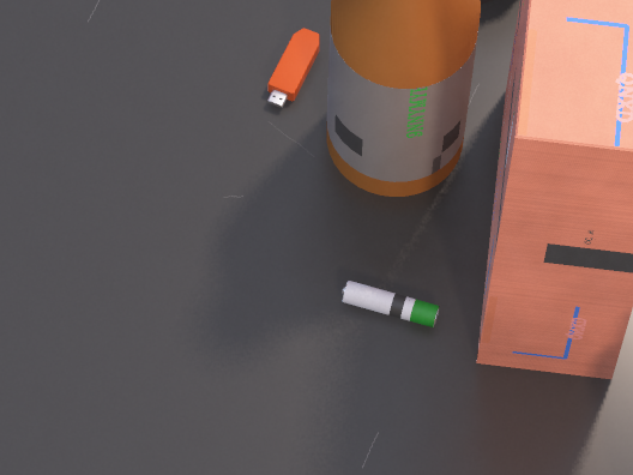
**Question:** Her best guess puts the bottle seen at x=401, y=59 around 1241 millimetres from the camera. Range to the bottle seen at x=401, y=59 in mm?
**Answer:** 1104

